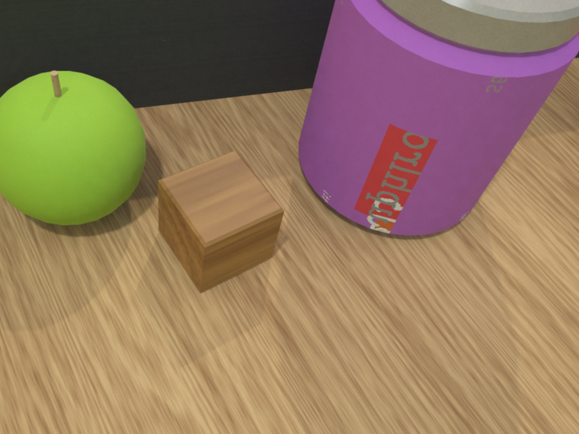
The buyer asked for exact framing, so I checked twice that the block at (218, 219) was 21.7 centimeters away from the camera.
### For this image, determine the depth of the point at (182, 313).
The camera is 23 centimeters from the point at (182, 313).

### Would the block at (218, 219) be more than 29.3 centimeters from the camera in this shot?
no

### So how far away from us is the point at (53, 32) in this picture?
The depth is 24.3 centimeters.

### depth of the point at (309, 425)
21.3 centimeters.

